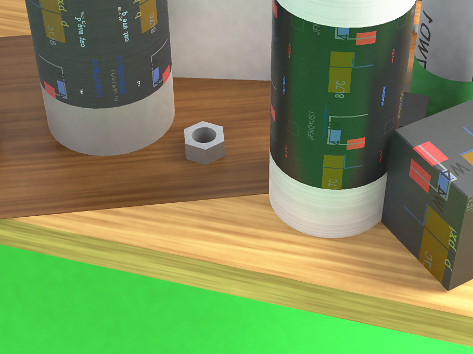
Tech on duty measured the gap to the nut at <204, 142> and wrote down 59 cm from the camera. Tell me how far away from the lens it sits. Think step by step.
Distance = 59.0 cm (given)
No estimate is needed, so the answer is 59.0 cm.
